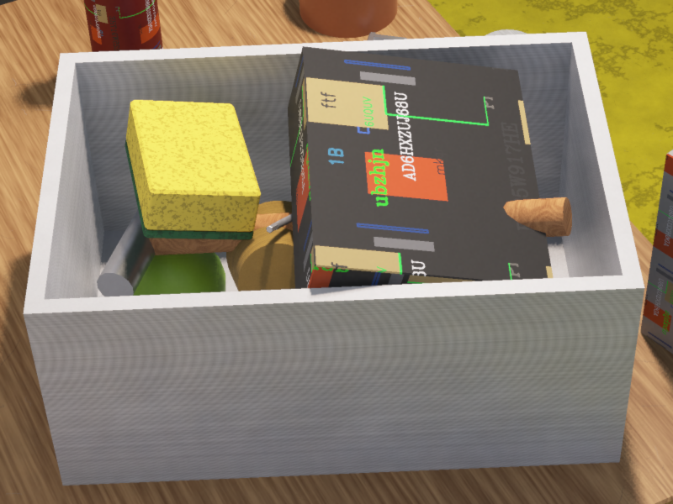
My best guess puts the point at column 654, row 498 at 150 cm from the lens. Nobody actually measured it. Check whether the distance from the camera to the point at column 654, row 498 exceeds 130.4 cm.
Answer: No.
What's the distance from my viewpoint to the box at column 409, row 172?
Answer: Roughly 108.6 cm.
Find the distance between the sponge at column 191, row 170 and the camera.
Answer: About 111.6 cm.
